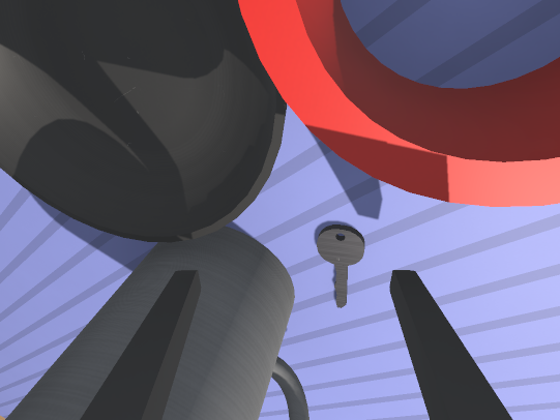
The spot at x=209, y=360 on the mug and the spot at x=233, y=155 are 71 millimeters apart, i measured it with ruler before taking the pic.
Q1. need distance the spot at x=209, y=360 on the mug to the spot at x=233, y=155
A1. 71 millimeters

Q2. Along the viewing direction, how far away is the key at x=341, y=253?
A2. 149 millimeters

